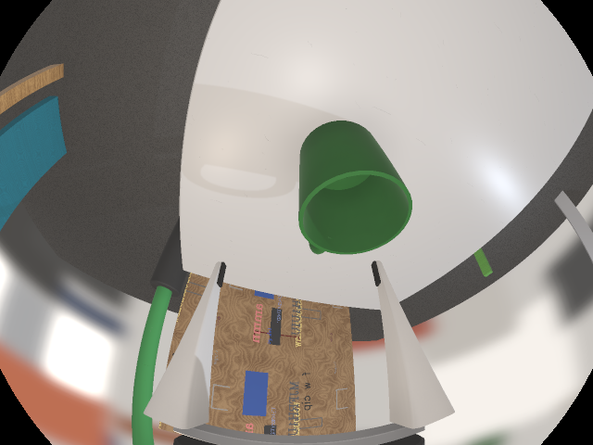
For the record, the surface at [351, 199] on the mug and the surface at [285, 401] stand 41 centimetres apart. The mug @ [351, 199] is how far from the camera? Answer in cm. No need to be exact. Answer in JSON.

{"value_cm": 15}

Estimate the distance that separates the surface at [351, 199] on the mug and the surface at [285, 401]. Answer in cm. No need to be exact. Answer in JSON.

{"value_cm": 41}

